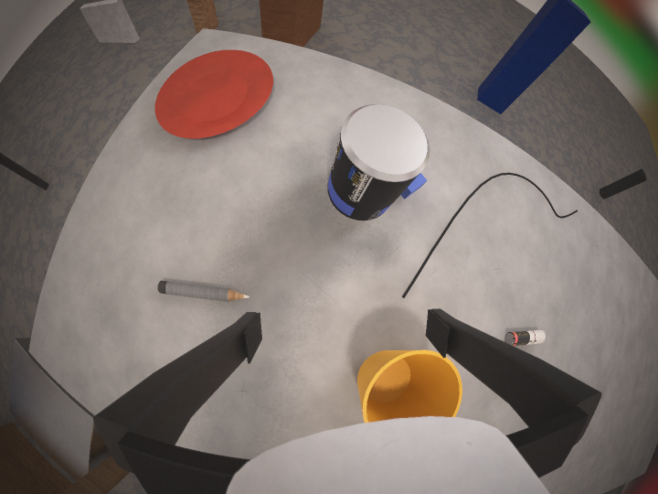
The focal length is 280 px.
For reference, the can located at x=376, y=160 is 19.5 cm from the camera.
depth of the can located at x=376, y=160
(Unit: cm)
19.5 cm.
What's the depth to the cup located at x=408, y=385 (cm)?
26.5 cm.
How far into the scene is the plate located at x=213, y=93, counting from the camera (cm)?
31.2 cm.
